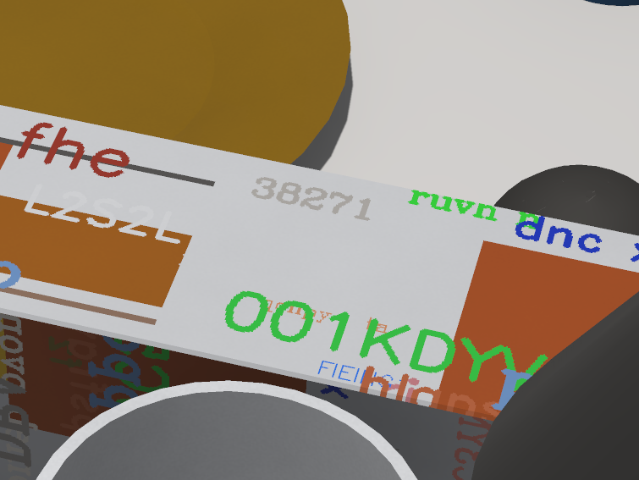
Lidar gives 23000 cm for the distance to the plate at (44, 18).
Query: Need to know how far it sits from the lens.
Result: Roughly 75.3 cm. The 23000 cm figure must have the wrong number or unit.
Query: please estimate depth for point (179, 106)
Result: Roughly 72.7 cm.
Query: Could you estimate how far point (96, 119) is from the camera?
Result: Around 72.1 cm.
